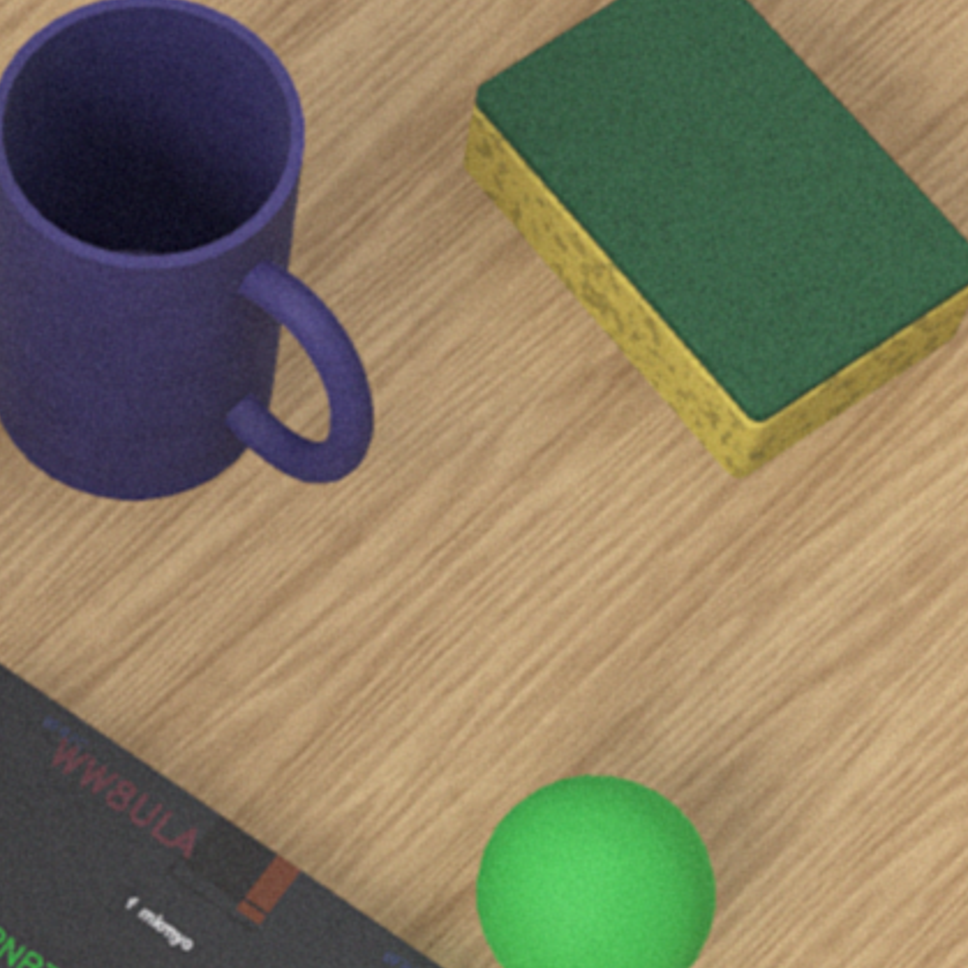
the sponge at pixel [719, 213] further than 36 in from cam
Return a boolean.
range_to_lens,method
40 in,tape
True
